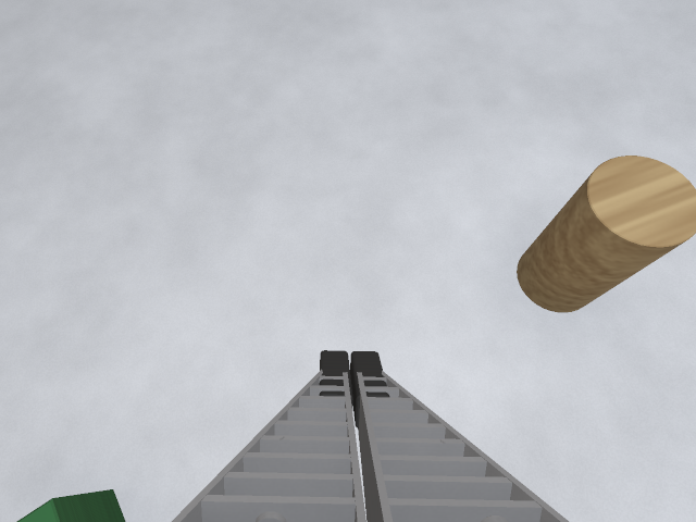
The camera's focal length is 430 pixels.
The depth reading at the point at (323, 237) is 22 cm.
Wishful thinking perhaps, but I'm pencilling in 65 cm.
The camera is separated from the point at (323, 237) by 22 cm.
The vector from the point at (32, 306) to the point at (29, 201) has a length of 7 cm.
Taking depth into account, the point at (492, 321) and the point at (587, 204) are 7 cm apart.
